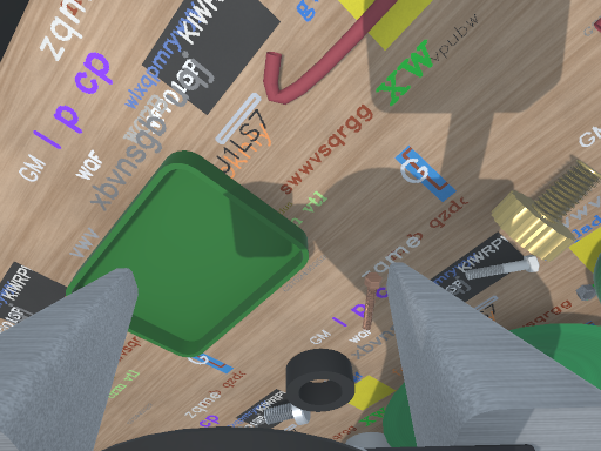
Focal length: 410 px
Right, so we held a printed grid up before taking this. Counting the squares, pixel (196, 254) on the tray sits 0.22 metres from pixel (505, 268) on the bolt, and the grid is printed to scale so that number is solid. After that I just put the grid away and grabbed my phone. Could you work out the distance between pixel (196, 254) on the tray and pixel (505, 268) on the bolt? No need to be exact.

0.22 metres

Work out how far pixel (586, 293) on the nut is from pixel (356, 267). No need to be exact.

0.19 metres

